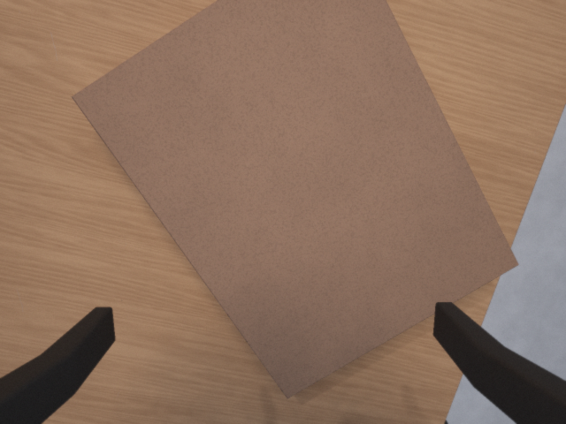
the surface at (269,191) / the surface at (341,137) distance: 1.9 inches
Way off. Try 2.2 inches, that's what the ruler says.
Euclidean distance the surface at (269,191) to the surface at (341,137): 2.2 inches
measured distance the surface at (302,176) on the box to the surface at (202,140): 2.5 inches
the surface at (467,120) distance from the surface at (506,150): 1.6 inches
